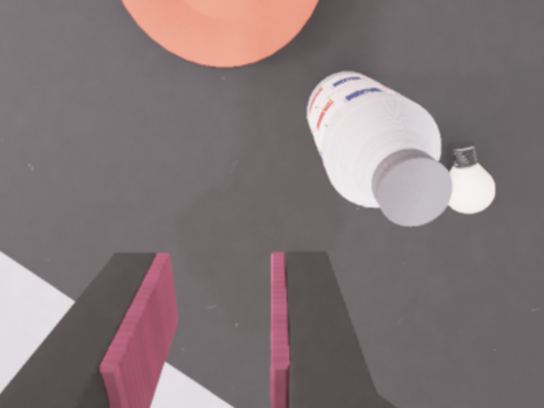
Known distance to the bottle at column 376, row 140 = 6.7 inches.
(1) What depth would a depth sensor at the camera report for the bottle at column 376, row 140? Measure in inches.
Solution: 6.7 inches
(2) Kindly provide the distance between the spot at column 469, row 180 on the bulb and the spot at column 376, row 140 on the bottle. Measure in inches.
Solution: 6.3 inches
